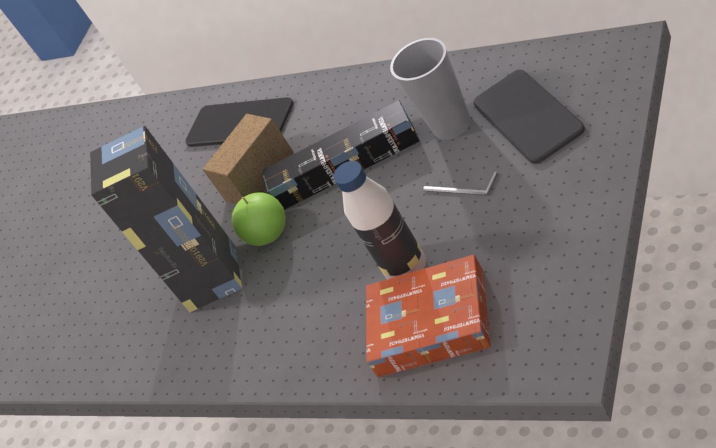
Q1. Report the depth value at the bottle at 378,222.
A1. 4.1 feet

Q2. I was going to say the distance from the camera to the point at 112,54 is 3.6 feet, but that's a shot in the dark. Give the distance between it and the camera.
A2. 10.3 feet

